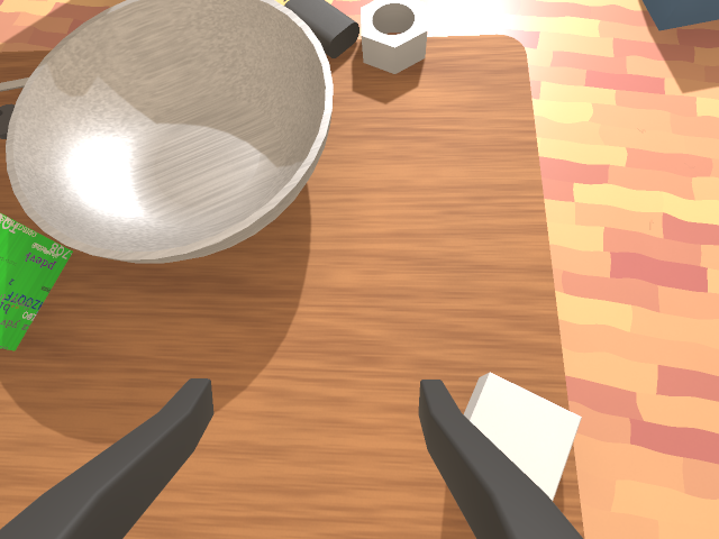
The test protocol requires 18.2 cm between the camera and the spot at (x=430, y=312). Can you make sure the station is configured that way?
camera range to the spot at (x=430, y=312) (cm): 17.7
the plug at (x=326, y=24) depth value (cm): 21.8
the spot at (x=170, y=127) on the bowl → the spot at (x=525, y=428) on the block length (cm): 20.7
